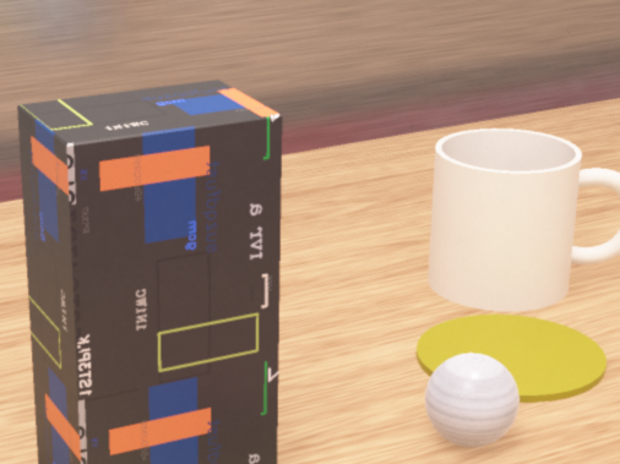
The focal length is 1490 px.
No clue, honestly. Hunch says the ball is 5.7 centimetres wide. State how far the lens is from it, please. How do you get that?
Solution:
Real size ≈ 4.1 cm
Endpoints: (425, 400), (518, 400)
Apparent size = 518 - 425 = 93 px
Distance from the camera = focal length × real size / apparent size = 1490 × 4.1 / 93 = 65.7 cm
